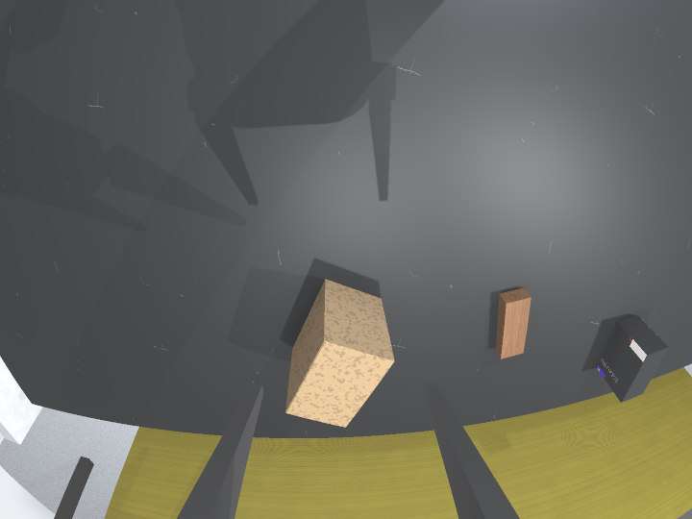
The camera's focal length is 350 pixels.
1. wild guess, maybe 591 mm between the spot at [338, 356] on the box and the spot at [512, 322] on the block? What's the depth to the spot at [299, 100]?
222 mm
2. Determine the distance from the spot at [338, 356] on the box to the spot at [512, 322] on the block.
176 mm
